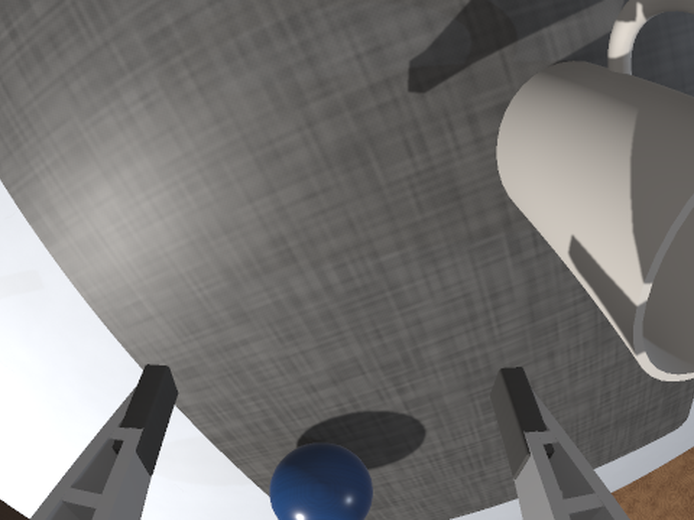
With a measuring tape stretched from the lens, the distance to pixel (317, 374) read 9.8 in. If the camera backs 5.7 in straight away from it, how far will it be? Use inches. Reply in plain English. It works out to 15.5 in.
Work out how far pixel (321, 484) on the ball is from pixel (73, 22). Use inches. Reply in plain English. A string stretched from pixel (321, 484) on the ball to pixel (73, 22) would measure 10.5 in.
